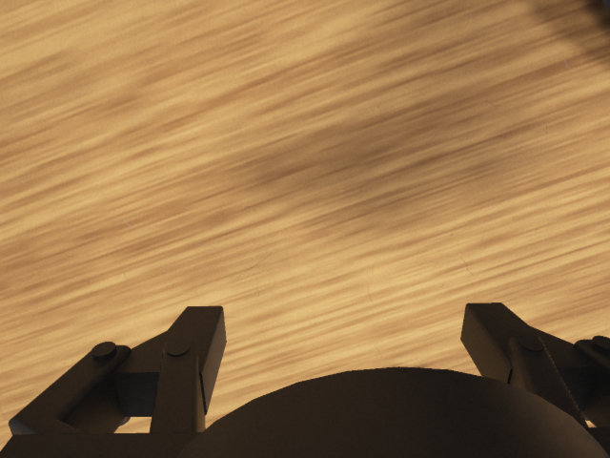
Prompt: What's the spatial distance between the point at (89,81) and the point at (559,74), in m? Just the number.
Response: 0.191

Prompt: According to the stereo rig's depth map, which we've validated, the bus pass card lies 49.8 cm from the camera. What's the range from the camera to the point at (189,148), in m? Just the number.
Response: 0.174

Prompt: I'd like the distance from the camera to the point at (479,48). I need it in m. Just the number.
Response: 0.165

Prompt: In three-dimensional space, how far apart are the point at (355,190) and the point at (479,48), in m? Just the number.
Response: 0.075

